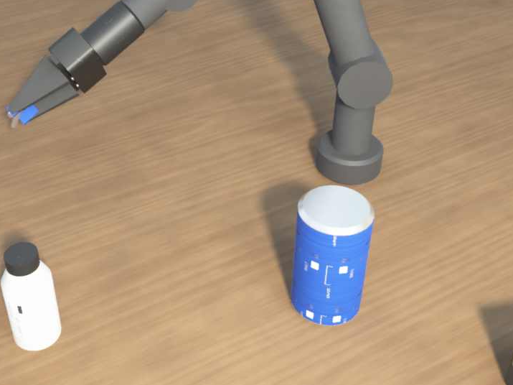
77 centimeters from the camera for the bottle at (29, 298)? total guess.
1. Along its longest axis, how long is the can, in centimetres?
13.2
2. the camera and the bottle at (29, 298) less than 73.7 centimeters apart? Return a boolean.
True
